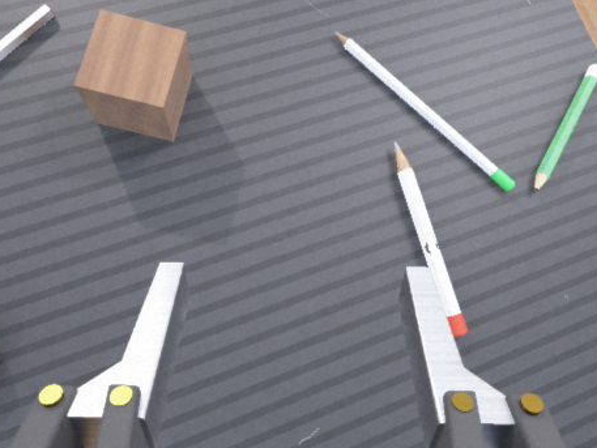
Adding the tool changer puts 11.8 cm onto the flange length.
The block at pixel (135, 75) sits 25.5 cm from the camera.
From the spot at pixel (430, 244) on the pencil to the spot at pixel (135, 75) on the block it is 18.6 cm.
